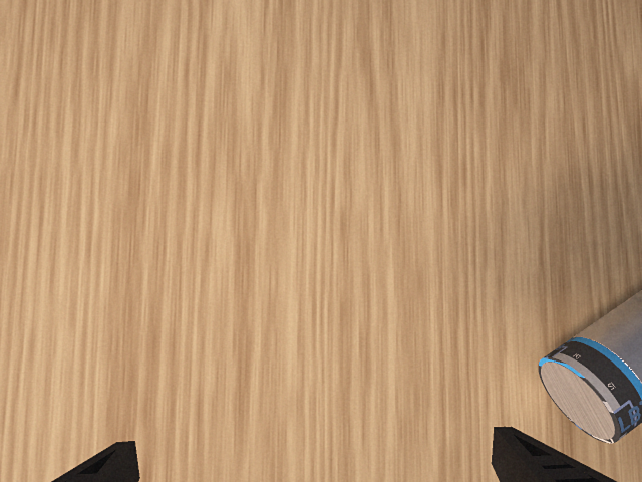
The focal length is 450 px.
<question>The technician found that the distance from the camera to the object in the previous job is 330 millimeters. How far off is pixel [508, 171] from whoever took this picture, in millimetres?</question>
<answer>About 181 mm.</answer>
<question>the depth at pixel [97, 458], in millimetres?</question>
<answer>About 76 mm.</answer>
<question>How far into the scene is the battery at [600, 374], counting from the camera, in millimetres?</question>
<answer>About 146 mm.</answer>
